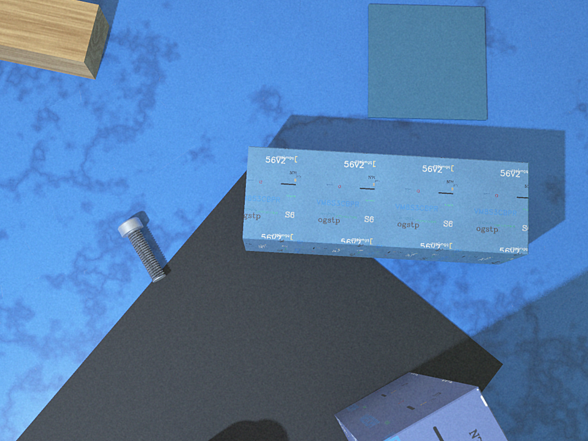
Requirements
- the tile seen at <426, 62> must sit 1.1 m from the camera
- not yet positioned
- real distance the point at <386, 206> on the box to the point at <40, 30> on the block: 0.301 m
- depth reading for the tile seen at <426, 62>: 0.652 m
